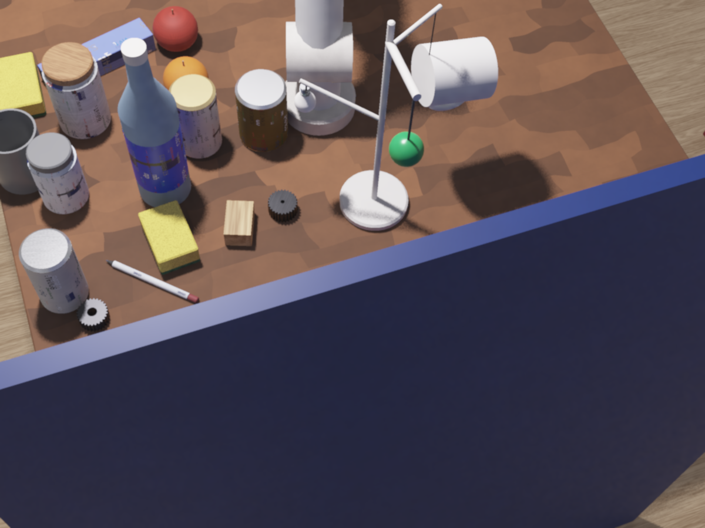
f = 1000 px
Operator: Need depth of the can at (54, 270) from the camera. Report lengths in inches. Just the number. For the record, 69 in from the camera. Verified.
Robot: 69
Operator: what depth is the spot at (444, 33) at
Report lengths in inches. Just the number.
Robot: 89.6
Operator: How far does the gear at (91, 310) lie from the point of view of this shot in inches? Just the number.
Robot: 74
